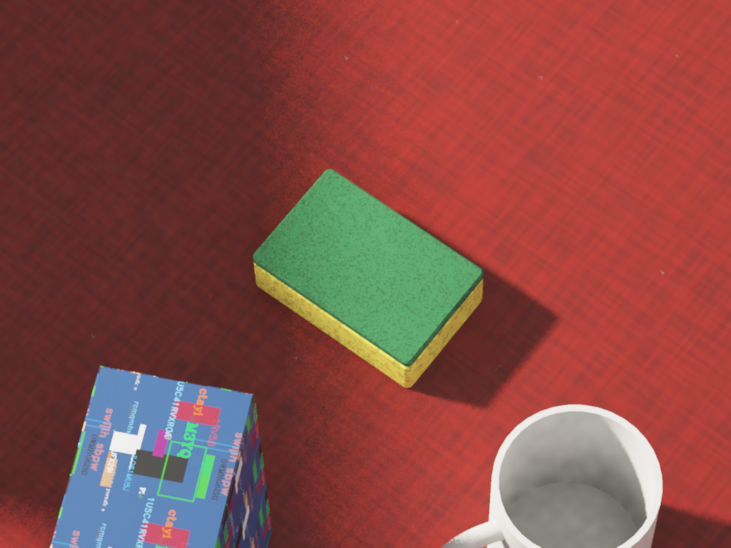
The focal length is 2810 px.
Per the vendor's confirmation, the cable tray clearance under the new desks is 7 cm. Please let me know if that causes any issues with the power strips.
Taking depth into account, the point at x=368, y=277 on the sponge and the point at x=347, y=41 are 16 cm apart.
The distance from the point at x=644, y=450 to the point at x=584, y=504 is 9 cm.
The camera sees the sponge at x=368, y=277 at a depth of 138 cm.
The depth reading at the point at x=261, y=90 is 147 cm.
